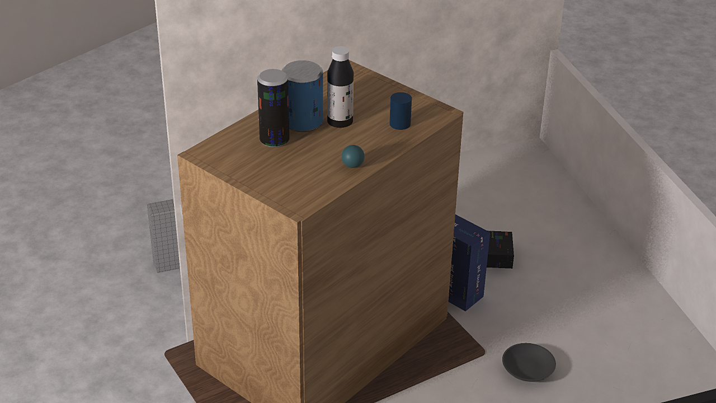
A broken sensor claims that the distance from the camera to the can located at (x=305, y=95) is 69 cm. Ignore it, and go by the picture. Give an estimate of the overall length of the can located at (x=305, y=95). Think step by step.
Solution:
Depth ≈ 217.6 cm
Opposite edges: (301, 60), (310, 130)
Apparent size = √((310 − 301)² + (130 − 60)²) = 71 px
Focal length ≈ 1220 px
Real size = depth × apparent size / focal length = 217.6 × 71 / 1220 = 12.7 cm
